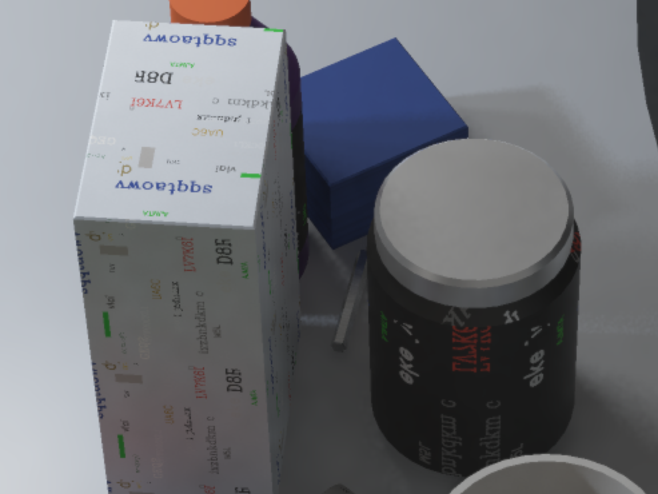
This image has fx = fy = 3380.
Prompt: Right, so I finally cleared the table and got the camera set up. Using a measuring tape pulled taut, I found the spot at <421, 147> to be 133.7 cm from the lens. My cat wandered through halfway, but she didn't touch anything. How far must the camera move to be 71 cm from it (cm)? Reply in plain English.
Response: That would be 62.7 cm.

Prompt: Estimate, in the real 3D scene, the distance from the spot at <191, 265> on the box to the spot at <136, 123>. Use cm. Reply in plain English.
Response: I get 5.5 cm.

